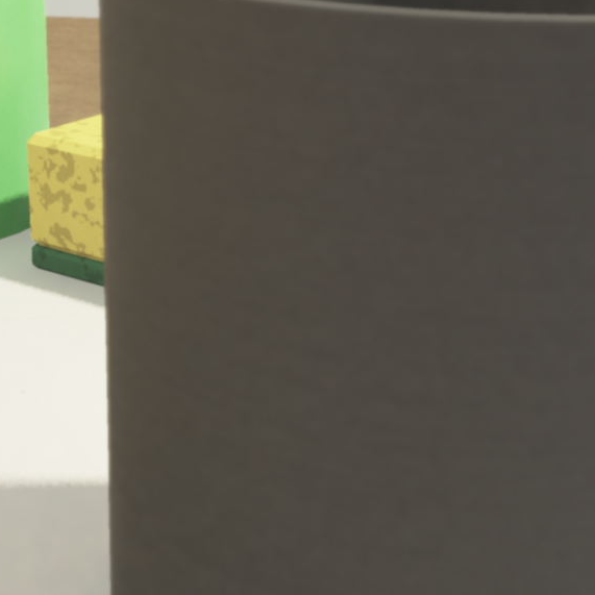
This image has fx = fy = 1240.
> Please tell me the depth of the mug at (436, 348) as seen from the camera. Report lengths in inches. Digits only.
4.7
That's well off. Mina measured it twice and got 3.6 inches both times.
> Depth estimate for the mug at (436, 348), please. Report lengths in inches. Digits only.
3.6
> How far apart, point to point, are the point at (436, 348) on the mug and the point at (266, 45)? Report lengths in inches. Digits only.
1
